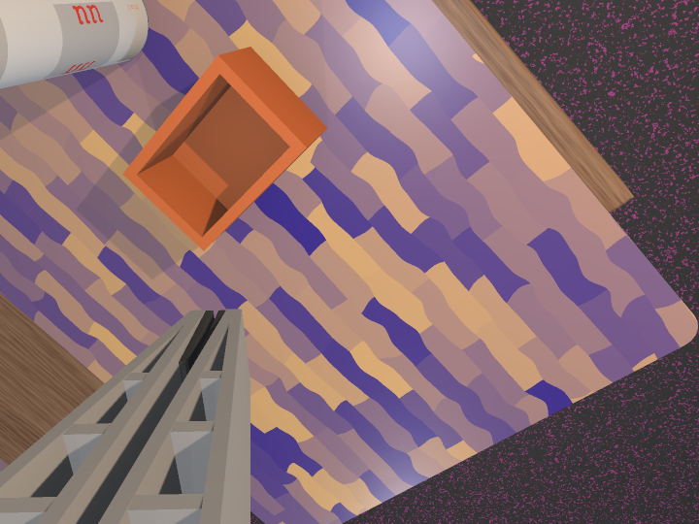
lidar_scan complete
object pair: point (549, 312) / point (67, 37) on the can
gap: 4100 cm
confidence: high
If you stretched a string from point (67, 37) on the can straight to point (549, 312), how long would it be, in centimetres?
That 4100 cm doesn't fit this picture. I'd estimate 32.9 cm.
